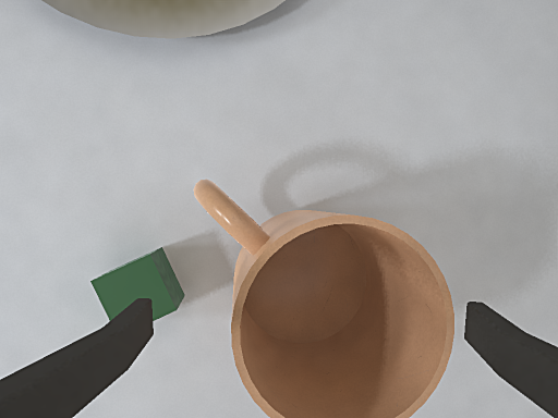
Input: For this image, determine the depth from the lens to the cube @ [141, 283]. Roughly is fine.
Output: roughly 19cm
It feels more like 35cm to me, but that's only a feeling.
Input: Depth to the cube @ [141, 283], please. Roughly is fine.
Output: roughly 19cm
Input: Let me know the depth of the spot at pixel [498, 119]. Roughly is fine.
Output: roughly 24cm
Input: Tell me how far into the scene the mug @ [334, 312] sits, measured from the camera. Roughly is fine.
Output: roughly 23cm
